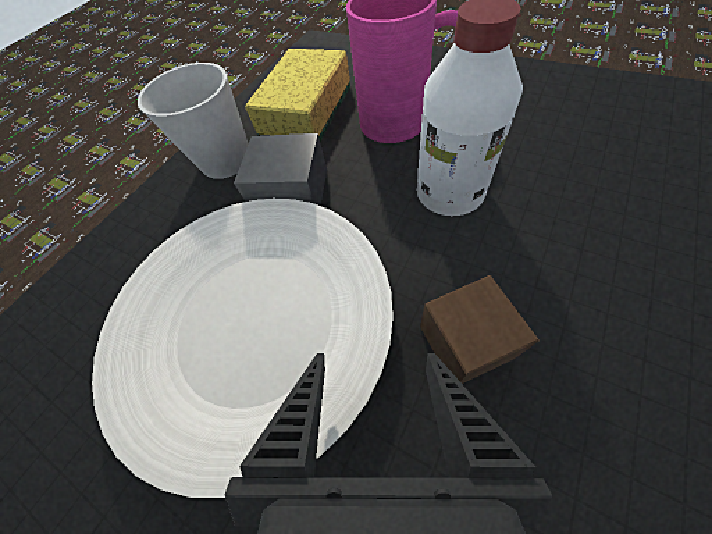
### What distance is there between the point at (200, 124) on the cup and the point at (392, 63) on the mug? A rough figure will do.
I get 16 cm.

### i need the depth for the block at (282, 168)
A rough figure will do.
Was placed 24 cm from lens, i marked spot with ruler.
The camera is 24 cm from the block at (282, 168).

